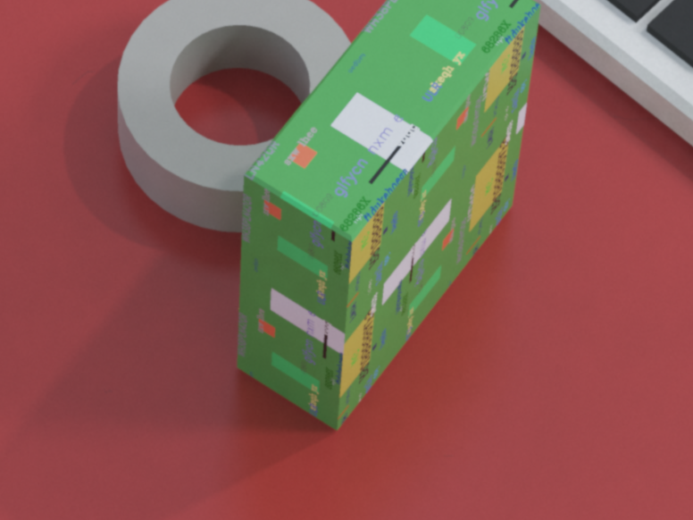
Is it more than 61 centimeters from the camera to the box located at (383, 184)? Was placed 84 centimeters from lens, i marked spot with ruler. Yes
